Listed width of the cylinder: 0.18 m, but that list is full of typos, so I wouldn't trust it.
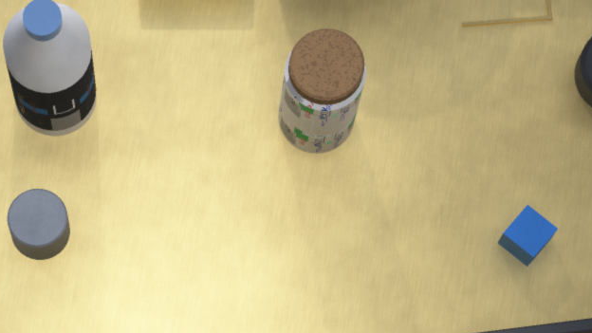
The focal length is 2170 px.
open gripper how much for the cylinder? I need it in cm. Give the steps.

Depth: about 178.2 cm
Endpoints: (11, 232), (67, 215)
Apparent size = sqrt((67 - 11)^2 + (232 - 215)^2) = 59 px
Actual size = depth * apparent size / focal length = 178.2 * 59 / 2170 = 4.8 cm
